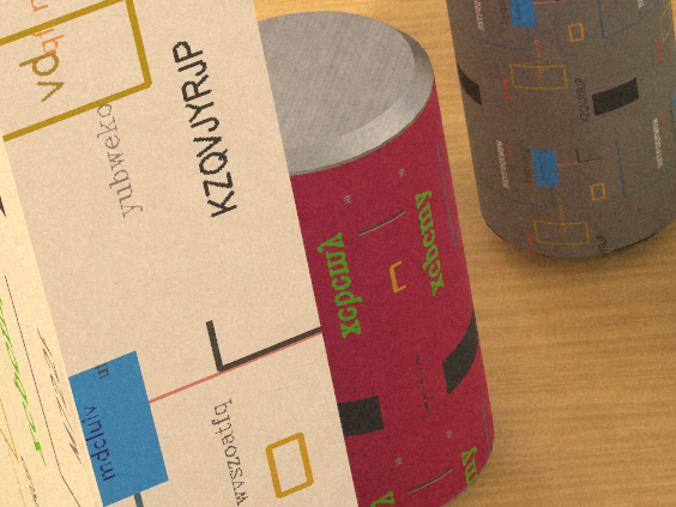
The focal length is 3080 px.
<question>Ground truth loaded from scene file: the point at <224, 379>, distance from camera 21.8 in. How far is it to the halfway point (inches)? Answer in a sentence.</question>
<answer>That would be 10.9 in.</answer>
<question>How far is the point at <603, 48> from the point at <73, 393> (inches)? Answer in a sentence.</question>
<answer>I get 9 in.</answer>
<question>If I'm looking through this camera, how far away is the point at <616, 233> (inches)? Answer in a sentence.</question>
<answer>The depth is 29.9 in.</answer>
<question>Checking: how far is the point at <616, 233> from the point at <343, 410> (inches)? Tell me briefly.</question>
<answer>4.5 in</answer>
